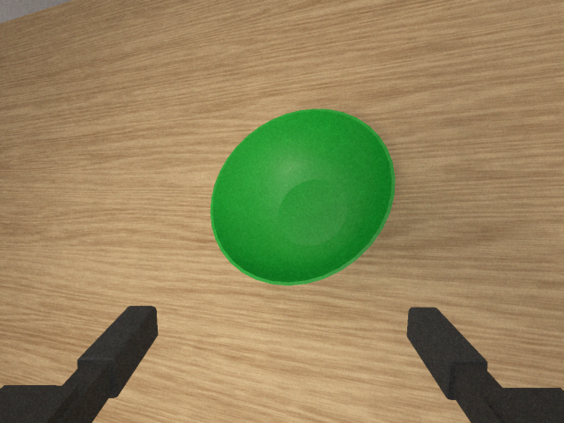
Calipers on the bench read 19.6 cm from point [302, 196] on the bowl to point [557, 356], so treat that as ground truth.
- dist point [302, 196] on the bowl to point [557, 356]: 19.6 cm
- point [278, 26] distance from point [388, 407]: 38 cm
